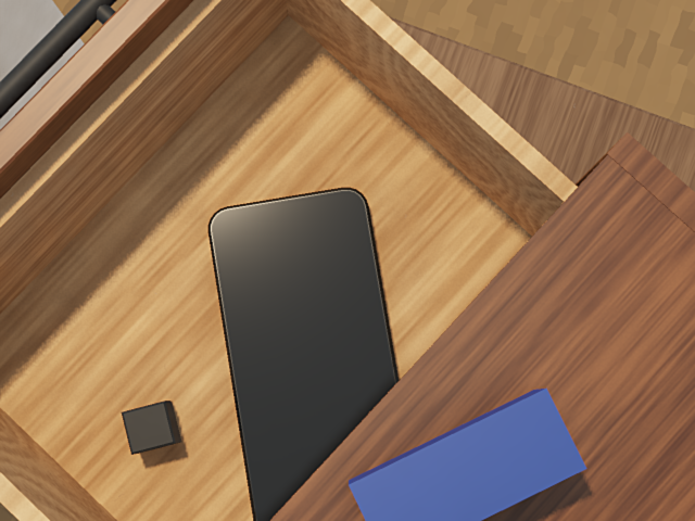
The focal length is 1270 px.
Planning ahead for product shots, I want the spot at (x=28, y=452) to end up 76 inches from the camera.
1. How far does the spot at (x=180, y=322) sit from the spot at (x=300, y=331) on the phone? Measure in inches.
~2.2 inches.
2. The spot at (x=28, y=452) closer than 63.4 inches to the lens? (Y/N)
Y.
